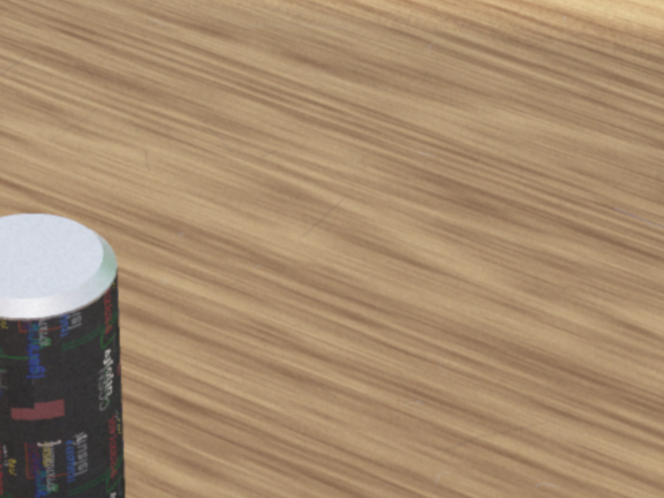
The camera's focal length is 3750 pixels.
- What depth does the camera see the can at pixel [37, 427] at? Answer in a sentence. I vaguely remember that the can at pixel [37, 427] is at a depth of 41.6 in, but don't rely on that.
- The distance between the lens and the can at pixel [37, 427] is 44.3 in.
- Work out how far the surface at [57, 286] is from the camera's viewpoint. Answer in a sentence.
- The range from the camera to the surface at [57, 286] is 43.6 in.
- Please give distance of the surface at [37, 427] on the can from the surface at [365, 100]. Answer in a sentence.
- The 3D distance between the surface at [37, 427] on the can and the surface at [365, 100] comes to 13.9 in.
